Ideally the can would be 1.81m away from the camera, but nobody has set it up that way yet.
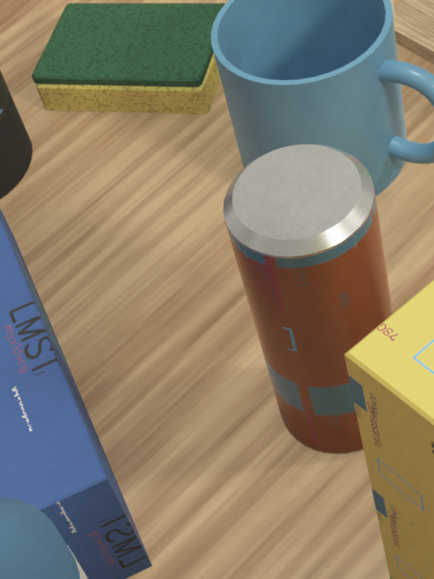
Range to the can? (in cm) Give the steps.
Physical span ≈ 5.2 cm
Edges: (250, 309), (389, 289)
Span in pixels = sqrt((389 - 250)^2 + (309 - 289)^2) = 140 px
Focal length ≈ 1230 px
Depth = focal length * physical span / span in pixels = 1230 * 5.2 / 140 = 45.7 cm
